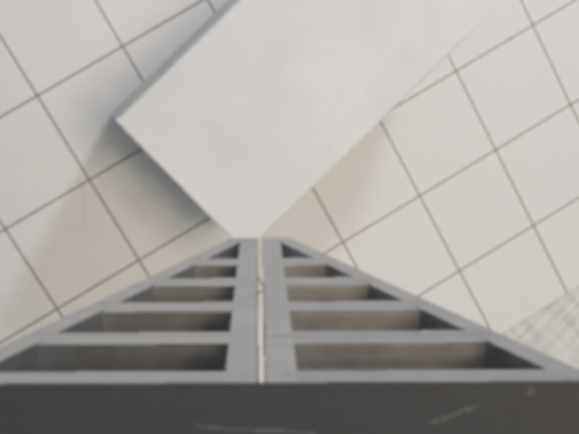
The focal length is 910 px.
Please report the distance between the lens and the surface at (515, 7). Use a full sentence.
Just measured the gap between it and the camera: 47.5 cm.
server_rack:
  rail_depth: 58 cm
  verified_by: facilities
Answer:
The camera sees the surface at (515, 7) at a depth of 47.5 cm.
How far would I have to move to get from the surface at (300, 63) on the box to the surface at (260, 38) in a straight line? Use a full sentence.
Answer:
The distance from the surface at (300, 63) on the box to the surface at (260, 38) is 1.9 cm.
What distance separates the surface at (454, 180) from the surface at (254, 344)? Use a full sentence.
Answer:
Going straight from the surface at (454, 180) to the surface at (254, 344) covers 40.1 cm.
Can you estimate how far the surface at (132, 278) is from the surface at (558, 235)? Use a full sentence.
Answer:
A string stretched from the surface at (558, 235) to the surface at (132, 278) would measure 23.1 cm.
